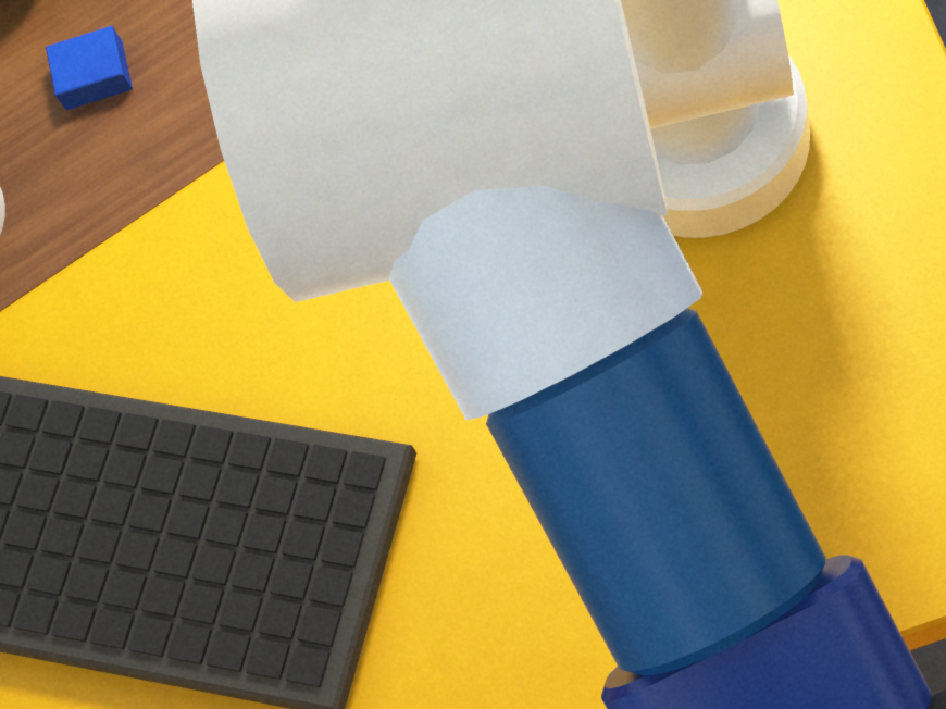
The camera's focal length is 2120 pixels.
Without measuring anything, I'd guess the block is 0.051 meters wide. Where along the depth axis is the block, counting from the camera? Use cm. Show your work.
Real span ≈ 3.9 cm
Endpoints: (52, 79), (125, 56)
Apparent span = sqrt((125 - 52)^2 + (79 - 56)^2) = 77 px
Depth = focal length * real span / apparent span = 2120 * 3.9 / 77 = 107.4 cm
